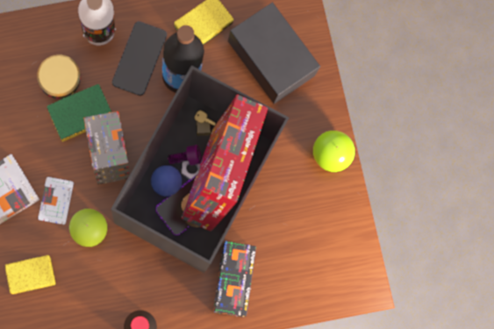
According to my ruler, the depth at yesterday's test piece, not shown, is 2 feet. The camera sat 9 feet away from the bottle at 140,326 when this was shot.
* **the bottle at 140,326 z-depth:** 9 feet
